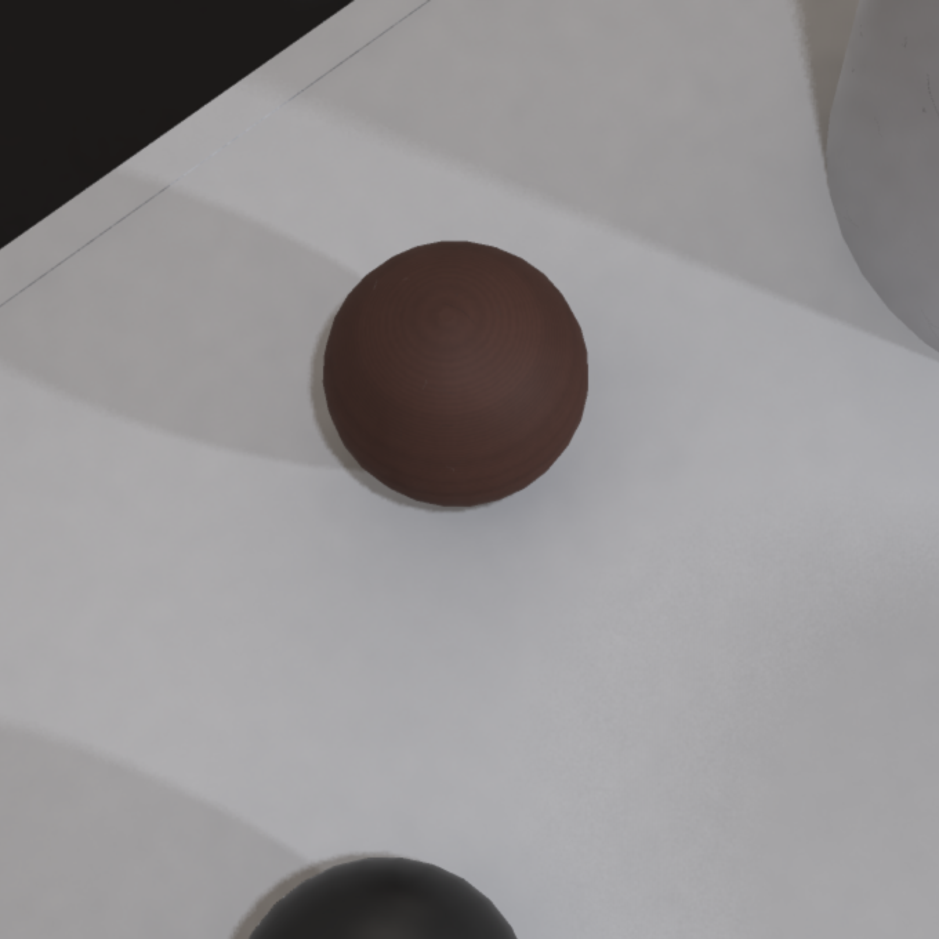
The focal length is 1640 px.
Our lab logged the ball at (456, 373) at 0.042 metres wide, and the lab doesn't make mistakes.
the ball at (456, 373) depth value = 0.251 metres
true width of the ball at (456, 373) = 0.042 metres
